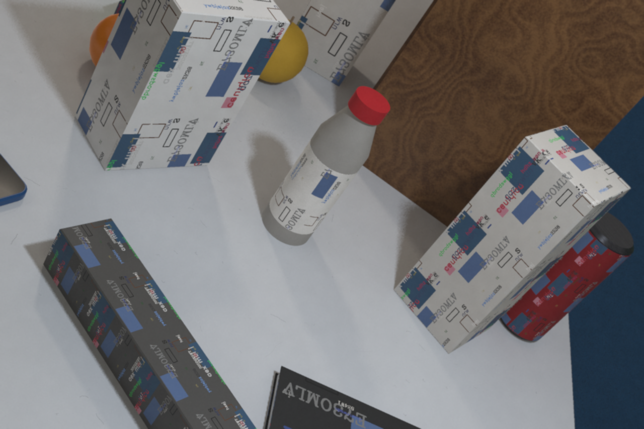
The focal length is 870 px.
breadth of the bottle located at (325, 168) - 44mm
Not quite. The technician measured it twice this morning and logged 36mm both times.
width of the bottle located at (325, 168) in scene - 36mm
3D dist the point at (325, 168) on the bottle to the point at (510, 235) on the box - 125mm
